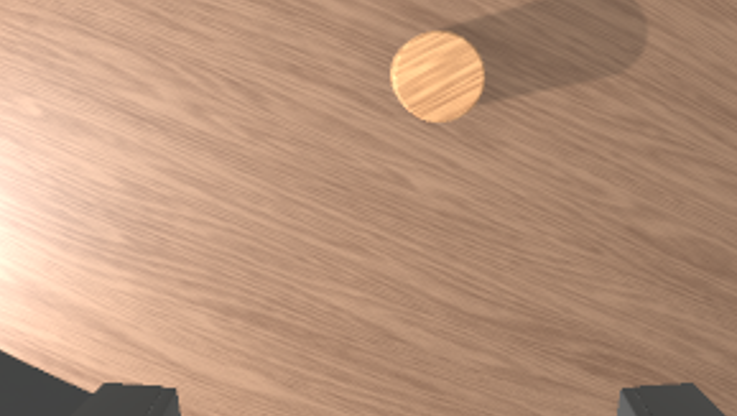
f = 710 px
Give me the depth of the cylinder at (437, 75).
348 mm
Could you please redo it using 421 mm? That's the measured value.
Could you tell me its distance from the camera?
421 mm
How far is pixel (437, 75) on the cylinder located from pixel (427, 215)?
116 mm
